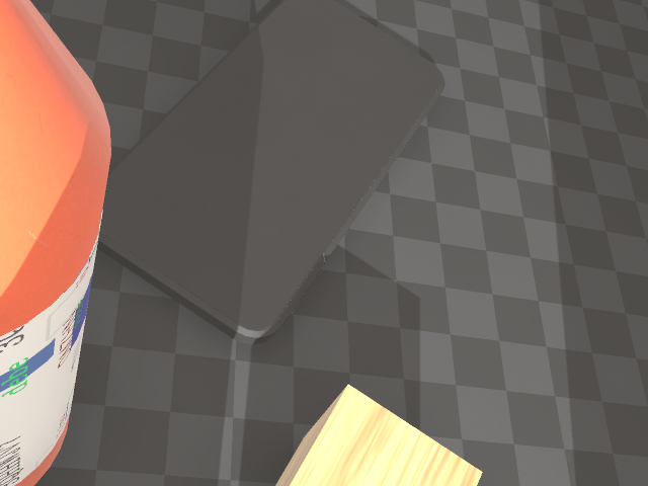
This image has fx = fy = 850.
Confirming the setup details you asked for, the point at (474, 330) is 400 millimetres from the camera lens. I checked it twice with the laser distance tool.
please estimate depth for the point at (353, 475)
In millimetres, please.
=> 283 millimetres
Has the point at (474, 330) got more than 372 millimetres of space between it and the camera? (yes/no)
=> Yes
